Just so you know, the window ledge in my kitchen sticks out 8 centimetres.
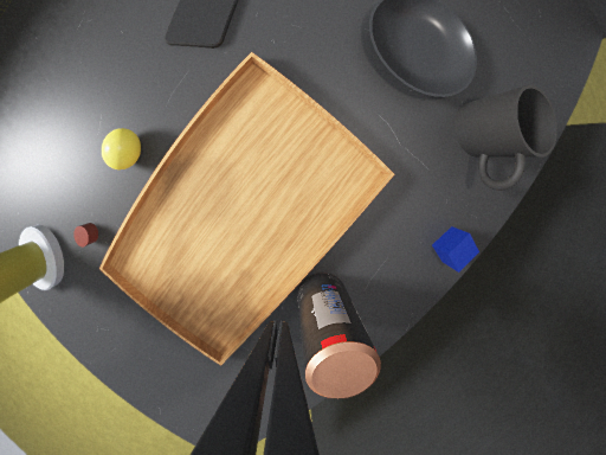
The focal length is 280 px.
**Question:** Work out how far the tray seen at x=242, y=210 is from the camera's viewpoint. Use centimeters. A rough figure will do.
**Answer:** About 27 centimetres from the camera.

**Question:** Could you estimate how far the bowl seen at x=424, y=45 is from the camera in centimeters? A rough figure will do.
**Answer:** About 24 centimetres from the camera.

